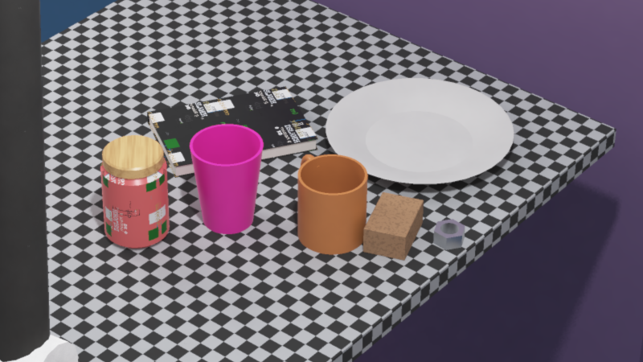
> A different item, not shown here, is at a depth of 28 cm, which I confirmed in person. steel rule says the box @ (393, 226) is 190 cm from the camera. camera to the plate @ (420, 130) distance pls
That's 208 cm.
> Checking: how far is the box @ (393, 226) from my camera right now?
According to the information above, 190 cm.
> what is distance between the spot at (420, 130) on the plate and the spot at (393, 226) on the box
Straight line: 21 cm.
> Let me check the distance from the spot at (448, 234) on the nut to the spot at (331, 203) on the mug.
Straight line: 13 cm.
